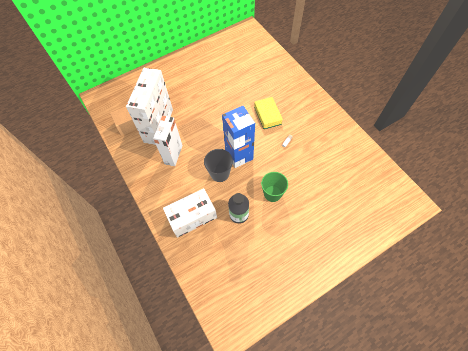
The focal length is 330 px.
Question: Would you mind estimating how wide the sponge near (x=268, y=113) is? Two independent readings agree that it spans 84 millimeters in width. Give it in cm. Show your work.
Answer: Physical size ~ 8.4 cm, as given
There's nothing to calculate: the width is 8.4 cm.
